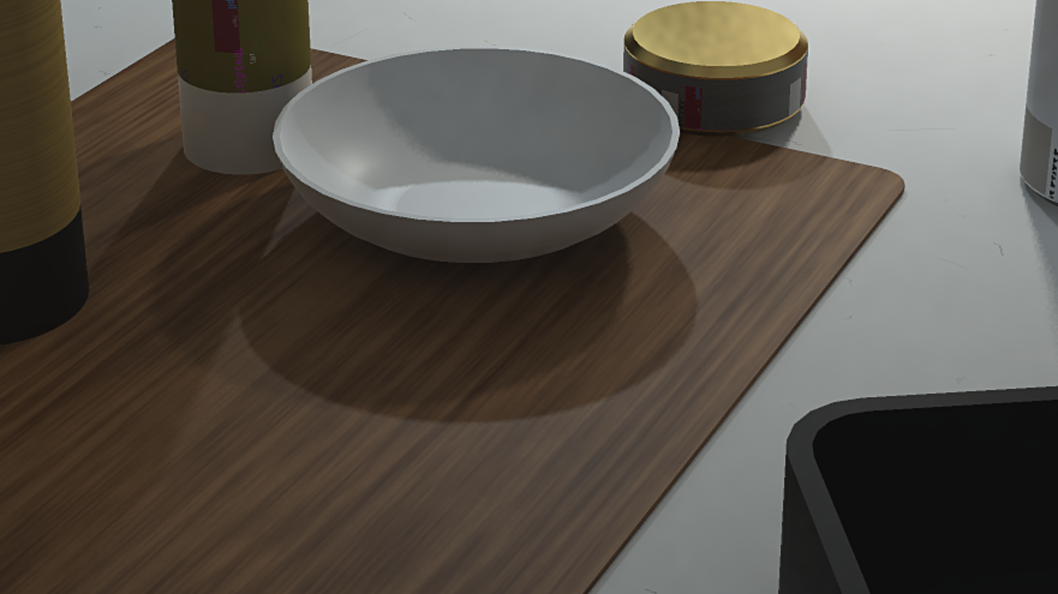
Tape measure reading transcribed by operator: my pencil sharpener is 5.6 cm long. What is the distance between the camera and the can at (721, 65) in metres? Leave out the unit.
1
